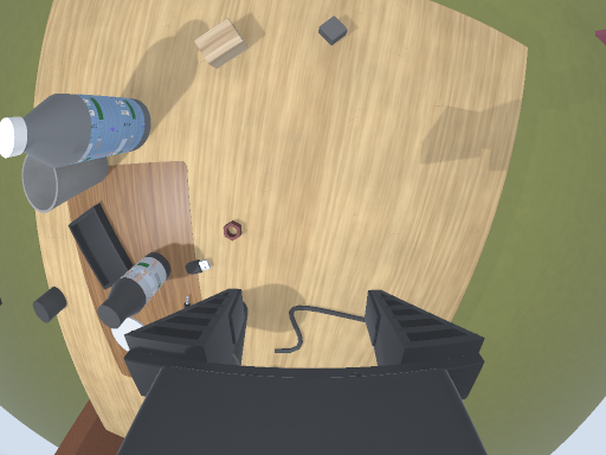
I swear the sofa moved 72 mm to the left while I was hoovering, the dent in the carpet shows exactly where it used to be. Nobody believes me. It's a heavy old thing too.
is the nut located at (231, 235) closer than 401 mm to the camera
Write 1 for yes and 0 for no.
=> 1
